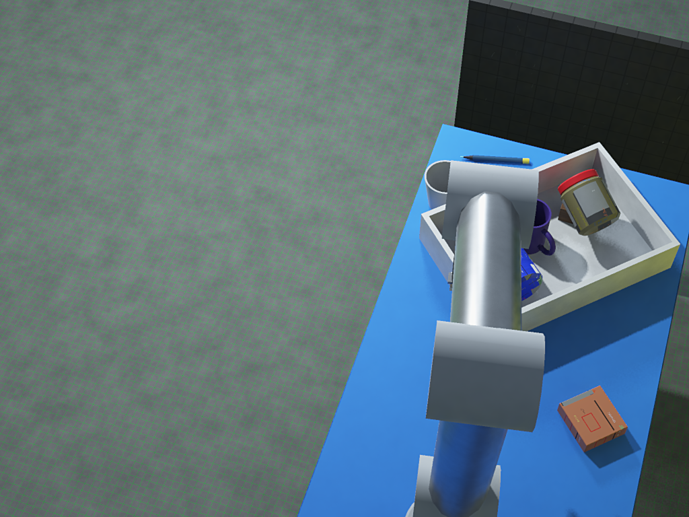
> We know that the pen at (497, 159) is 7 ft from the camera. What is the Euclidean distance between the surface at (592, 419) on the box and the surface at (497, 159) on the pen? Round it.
I get 2 ft.
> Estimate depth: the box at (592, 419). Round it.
It's 6 ft away.
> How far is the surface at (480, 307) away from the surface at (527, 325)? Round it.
I get 2 ft.
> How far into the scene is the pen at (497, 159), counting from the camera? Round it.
That's given as 7 ft.
